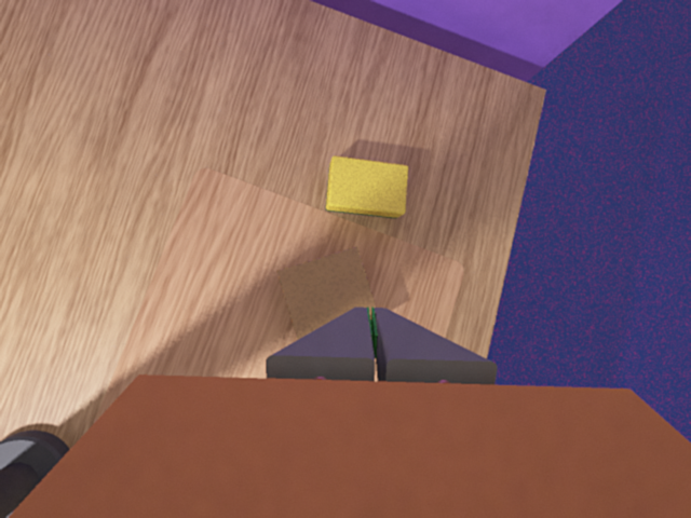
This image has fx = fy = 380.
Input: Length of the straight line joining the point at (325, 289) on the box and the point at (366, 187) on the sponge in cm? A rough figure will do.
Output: 13 centimeters
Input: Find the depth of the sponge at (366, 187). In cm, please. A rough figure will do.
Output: It's roughly 46 centimeters from the lens.
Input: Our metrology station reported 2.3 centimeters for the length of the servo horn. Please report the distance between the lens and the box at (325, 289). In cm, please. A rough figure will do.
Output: Around 44 centimeters.
